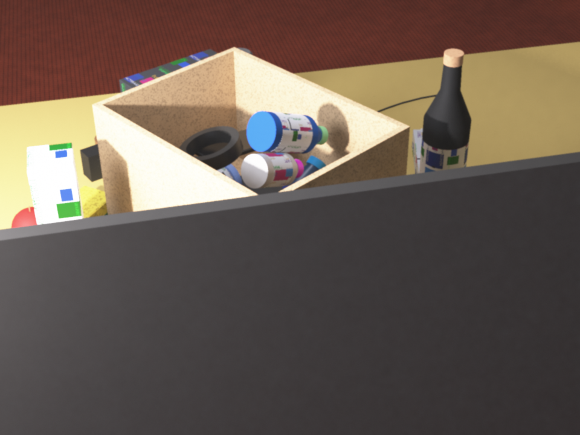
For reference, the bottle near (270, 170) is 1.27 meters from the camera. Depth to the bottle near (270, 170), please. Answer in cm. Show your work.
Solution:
Distance = 127.0 cm (your figure)
There's nothing to calculate: the depth is 127.0 cm.
